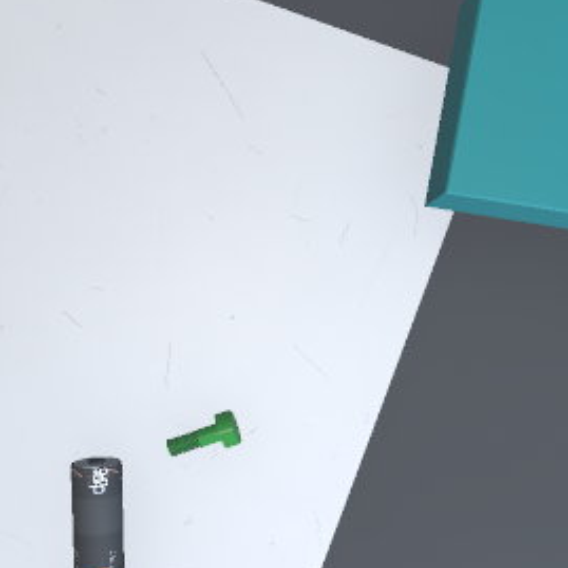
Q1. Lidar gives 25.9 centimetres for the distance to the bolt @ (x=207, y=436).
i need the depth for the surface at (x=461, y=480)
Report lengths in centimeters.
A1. 27.3

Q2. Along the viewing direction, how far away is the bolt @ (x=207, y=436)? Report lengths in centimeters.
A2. 25.9

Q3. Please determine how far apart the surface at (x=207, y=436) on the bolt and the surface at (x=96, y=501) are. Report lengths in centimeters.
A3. 5.3

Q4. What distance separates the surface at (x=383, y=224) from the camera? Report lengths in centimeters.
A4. 27.4

